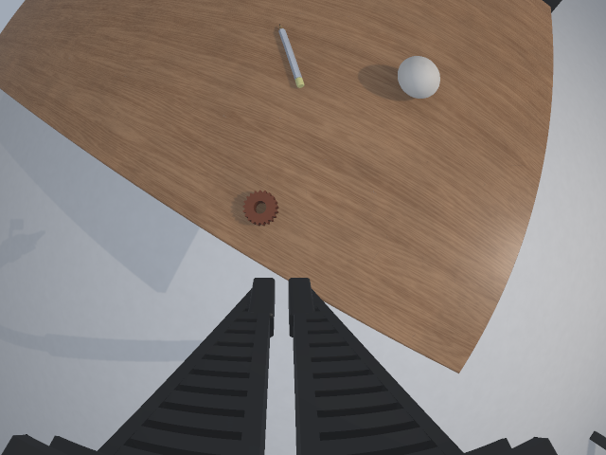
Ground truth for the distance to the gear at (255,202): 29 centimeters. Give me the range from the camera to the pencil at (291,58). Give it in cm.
31cm
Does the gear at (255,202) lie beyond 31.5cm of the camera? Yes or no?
No
